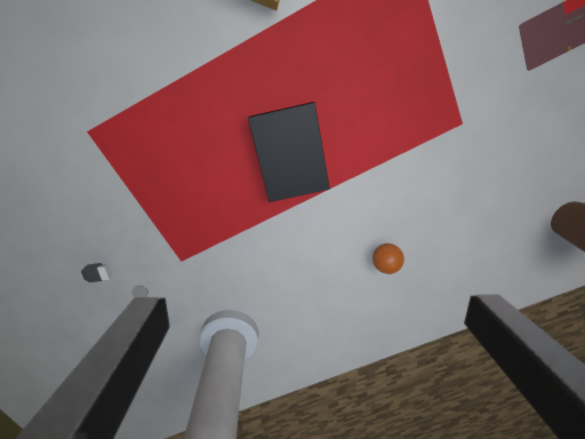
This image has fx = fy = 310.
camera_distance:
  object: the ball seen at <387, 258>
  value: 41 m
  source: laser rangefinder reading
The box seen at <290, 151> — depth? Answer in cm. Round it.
about 36 centimeters

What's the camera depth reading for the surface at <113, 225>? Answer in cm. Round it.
about 42 centimeters

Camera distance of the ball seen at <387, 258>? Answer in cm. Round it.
It looks closer to 41 centimeters, so I'd double-check that 41 m.

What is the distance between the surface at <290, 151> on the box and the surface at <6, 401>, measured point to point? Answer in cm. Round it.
about 63 centimeters

